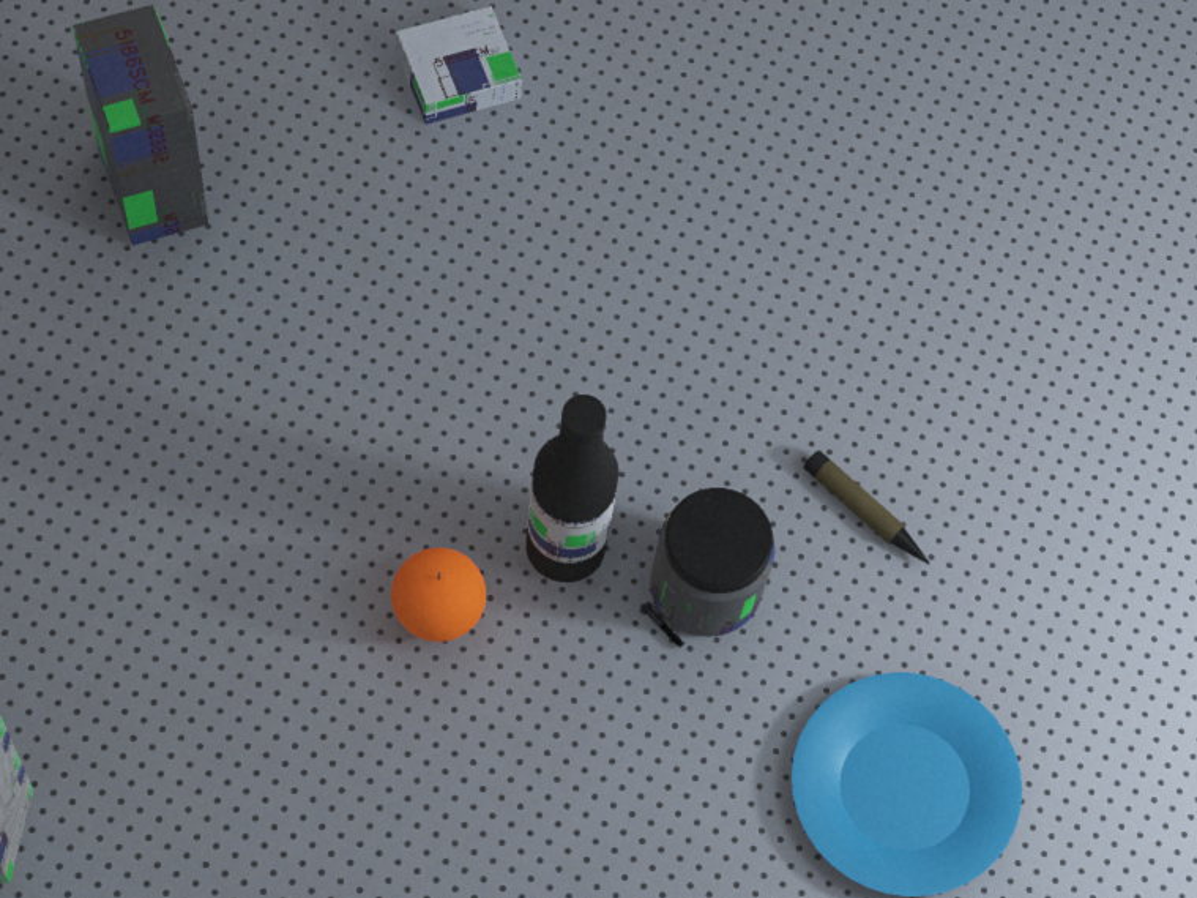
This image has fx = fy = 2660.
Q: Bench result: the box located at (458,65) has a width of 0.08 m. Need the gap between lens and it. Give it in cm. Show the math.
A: Actual size = 8.0 cm (your figure)
Edge pixels: (409, 78), (507, 51)
Size in the image = √((507 − 409)² + (78 − 51)²) = 102 px
Depth = focal length × actual size / size in the image = 2660 × 8.0 / 102 = 208.6 cm
